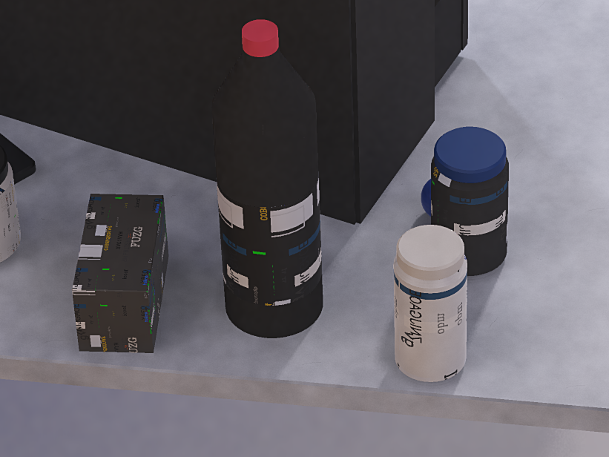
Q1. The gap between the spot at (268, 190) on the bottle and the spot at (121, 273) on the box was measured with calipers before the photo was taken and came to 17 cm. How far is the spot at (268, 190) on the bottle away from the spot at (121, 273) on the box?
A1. 17 cm.

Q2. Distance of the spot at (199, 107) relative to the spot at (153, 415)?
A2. 118 cm.

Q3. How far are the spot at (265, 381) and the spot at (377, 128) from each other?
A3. 28 cm.

